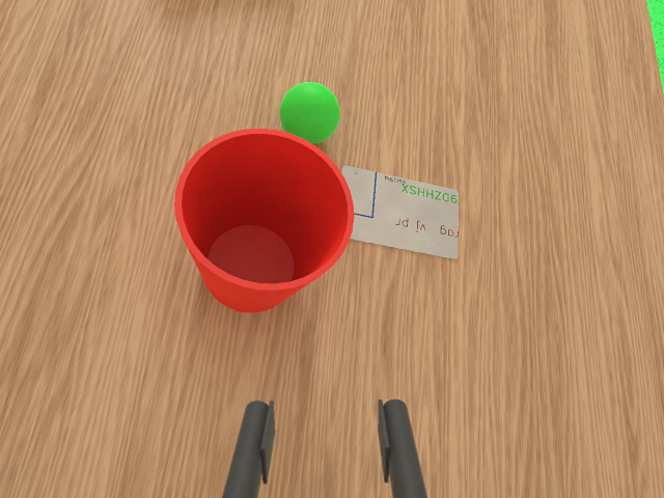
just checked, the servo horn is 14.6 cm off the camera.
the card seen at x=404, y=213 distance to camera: 35.4 cm.
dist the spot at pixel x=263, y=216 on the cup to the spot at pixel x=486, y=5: 29.5 cm.
